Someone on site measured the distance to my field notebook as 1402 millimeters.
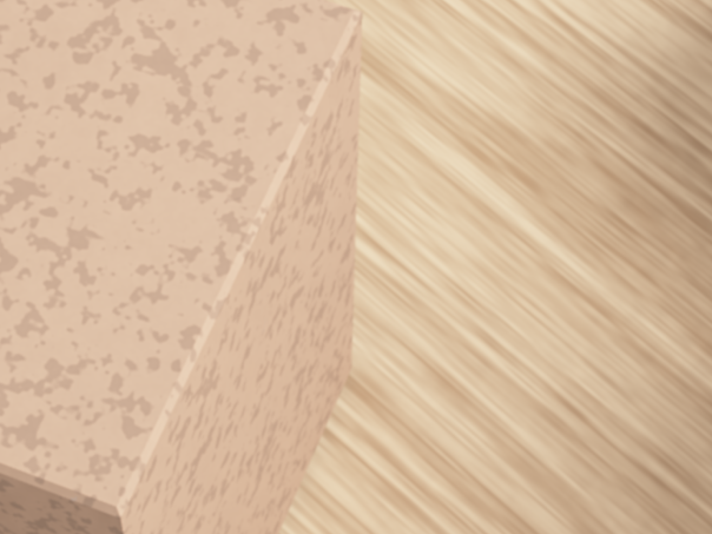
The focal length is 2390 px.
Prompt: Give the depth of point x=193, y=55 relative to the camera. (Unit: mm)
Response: Around 285 millimeters.

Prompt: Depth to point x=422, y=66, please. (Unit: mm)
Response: It's about 401 millimeters away.

